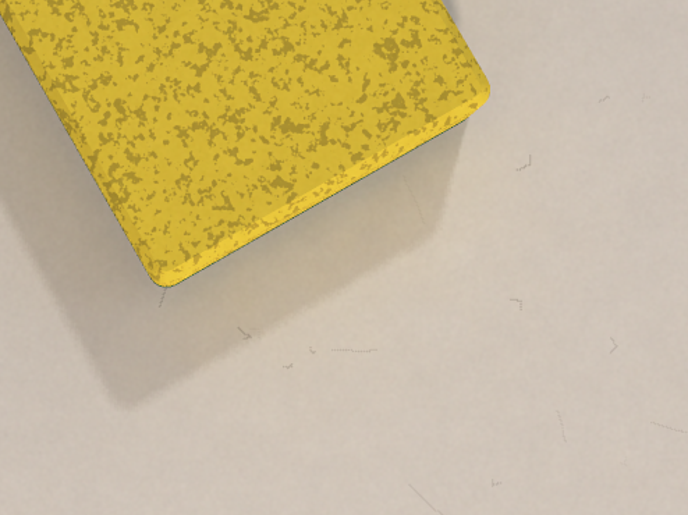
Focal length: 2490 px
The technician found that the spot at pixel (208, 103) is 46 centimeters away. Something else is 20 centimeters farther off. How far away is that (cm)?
66

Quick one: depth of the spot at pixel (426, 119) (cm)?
46.3

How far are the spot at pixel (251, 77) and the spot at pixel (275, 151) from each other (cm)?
1.4

